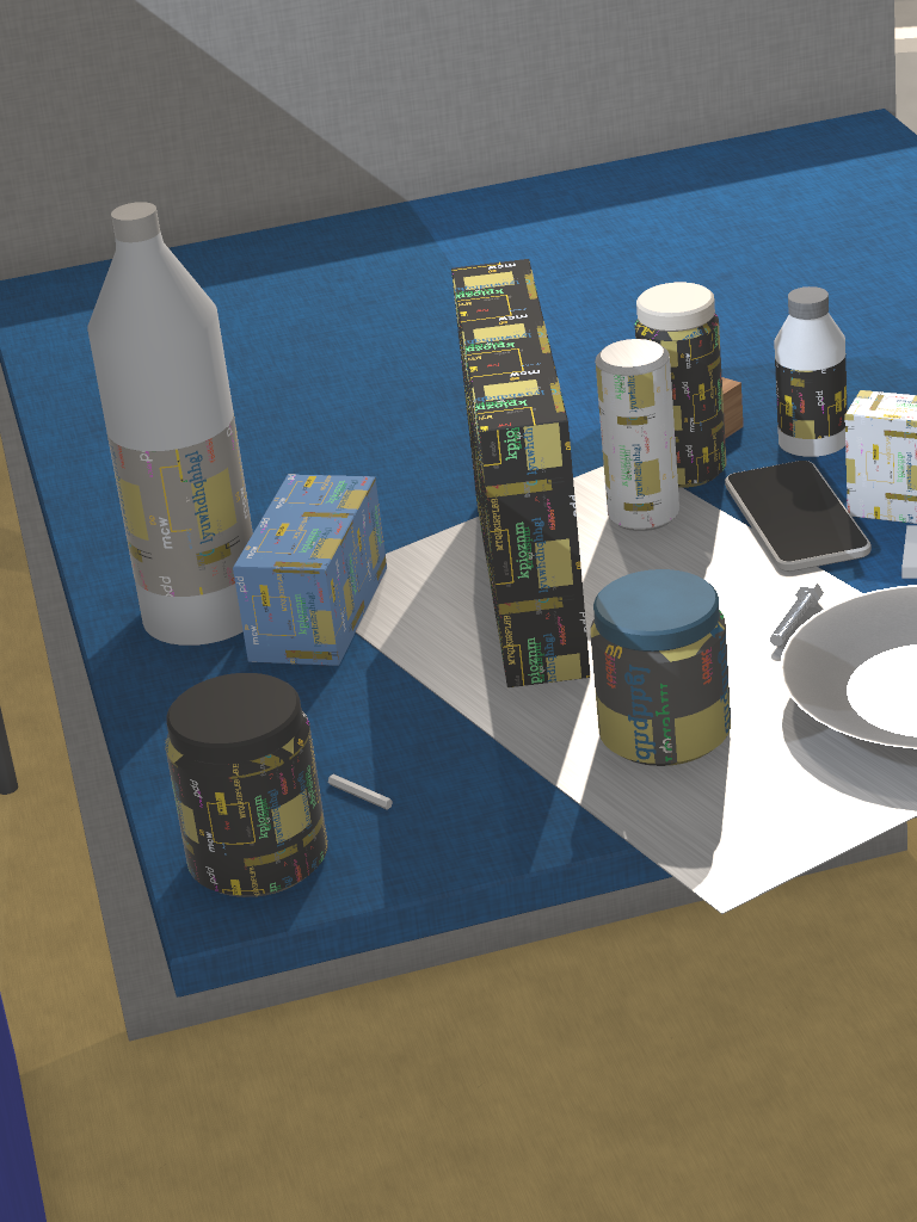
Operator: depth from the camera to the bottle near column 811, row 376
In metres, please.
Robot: 1.99m
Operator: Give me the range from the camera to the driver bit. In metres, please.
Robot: 1.7m
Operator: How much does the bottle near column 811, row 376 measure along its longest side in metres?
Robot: 0.13m
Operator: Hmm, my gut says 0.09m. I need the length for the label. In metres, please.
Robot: 0.13m
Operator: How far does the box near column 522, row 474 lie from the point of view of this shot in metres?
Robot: 1.71m
